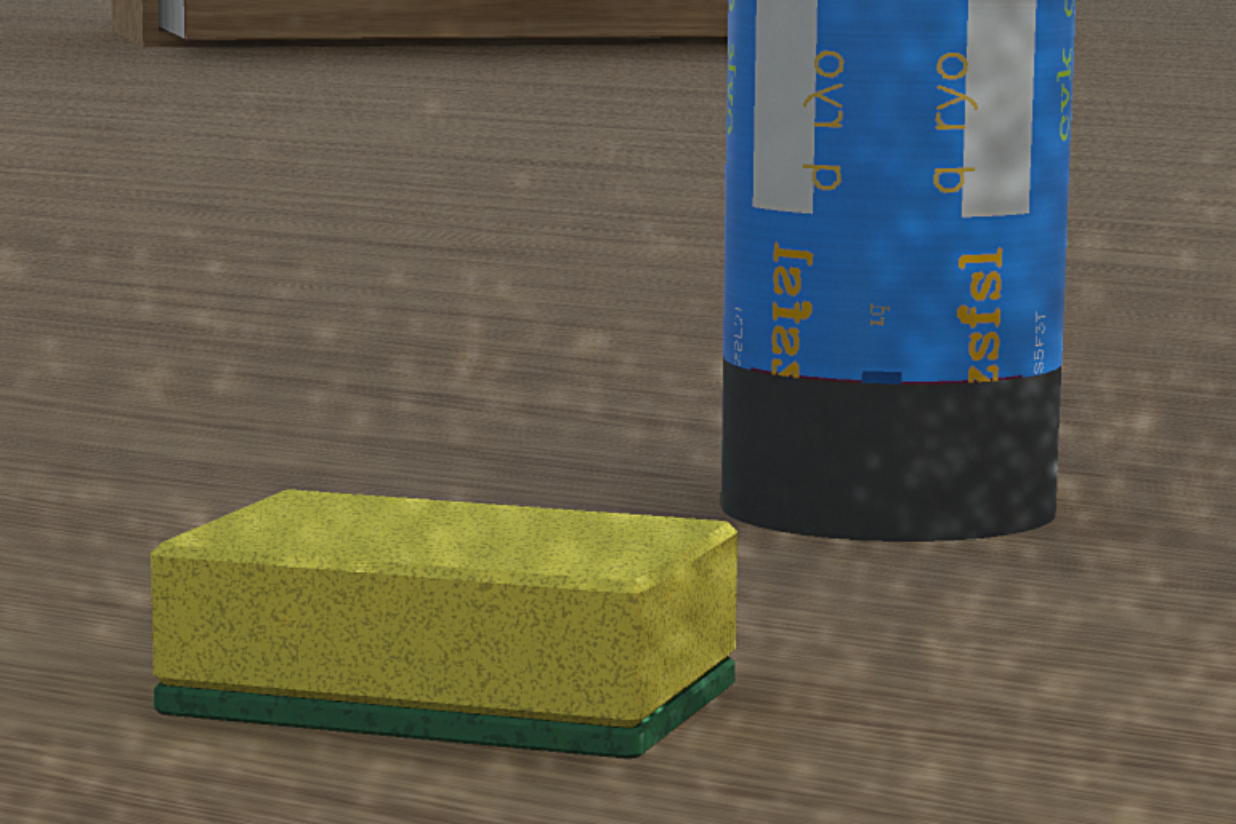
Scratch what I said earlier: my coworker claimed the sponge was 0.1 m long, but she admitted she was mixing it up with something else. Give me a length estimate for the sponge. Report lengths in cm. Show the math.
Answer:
Depth ~ 71.1 cm
Opposite edges: (152, 602), (734, 644)
Size in the image = sqrt((734 - 152)**2 + (644 - 602)**2) = 584 px
Focal length ~ 3520 px
Physical size = depth * size in the image / focal length = 71.1 * 584 / 3520 = 11.8 cm
